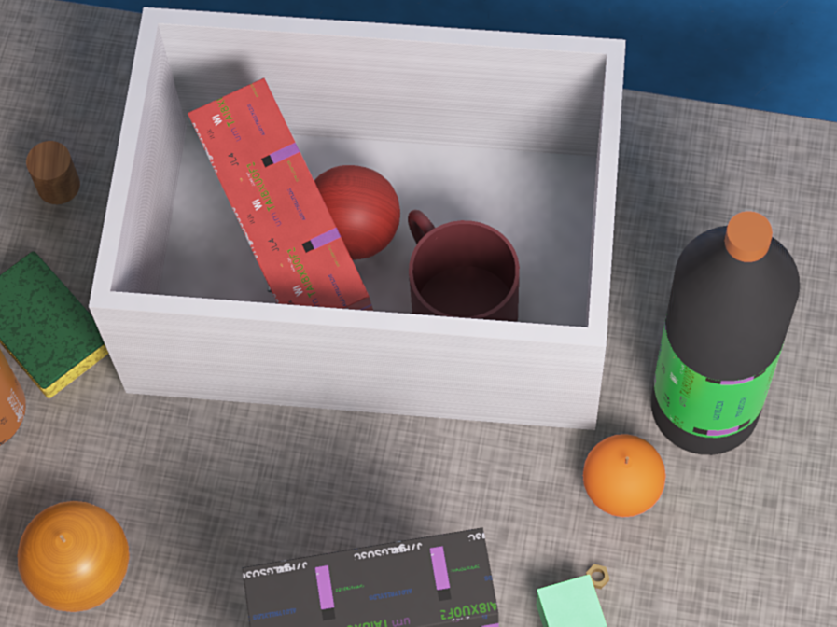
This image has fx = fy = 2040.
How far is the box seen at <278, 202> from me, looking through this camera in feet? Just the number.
5.1
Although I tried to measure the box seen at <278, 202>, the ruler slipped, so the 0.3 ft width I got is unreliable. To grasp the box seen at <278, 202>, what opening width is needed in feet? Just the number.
0.2
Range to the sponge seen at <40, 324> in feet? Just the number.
5.4
